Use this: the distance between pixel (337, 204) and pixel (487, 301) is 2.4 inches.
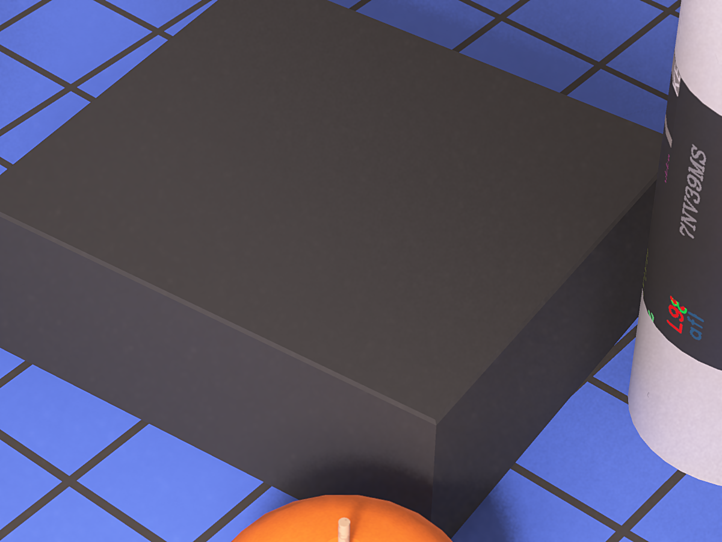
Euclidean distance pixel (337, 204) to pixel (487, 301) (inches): 2.4
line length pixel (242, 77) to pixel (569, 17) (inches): 7.1
